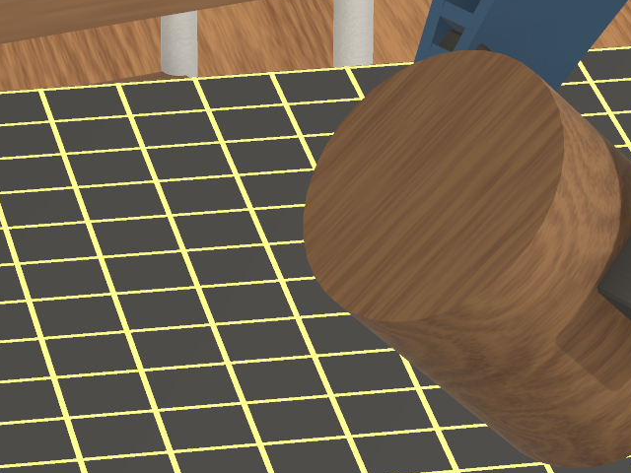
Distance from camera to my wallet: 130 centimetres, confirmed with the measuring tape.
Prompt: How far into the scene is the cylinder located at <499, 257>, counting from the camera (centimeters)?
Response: 66.9 centimetres

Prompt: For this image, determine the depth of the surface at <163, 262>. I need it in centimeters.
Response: 96.8 centimetres

